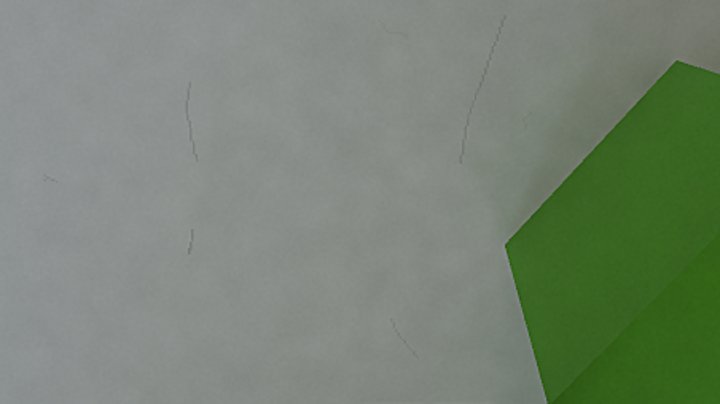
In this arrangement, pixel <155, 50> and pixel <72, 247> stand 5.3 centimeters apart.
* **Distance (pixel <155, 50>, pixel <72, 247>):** 5.3 centimeters
